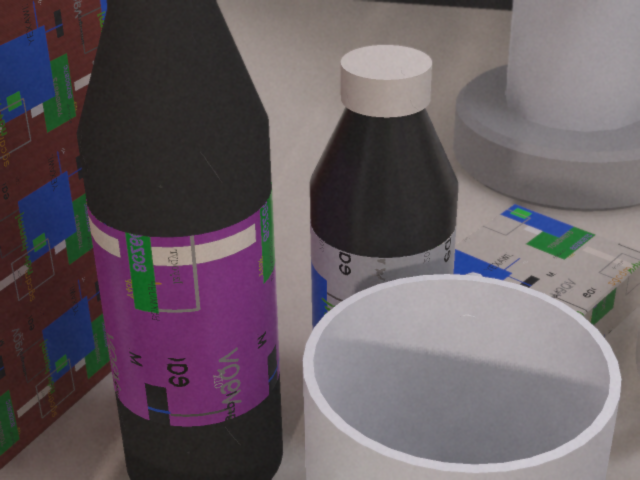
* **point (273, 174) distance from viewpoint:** 59.5 cm
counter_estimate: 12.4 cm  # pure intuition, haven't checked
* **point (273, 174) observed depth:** 59.5 cm
